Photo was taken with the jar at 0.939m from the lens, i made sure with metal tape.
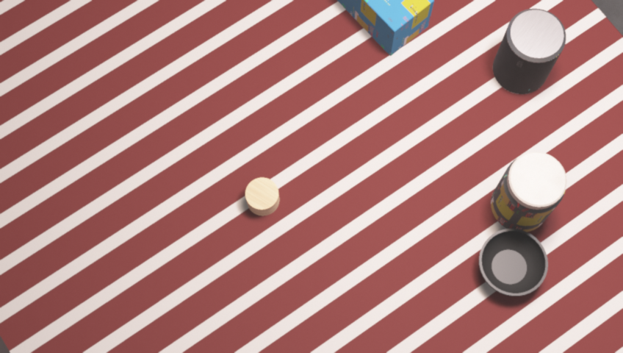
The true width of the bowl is 0.069m.
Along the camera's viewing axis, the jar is 0.939m out.
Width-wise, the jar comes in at 0.059m.
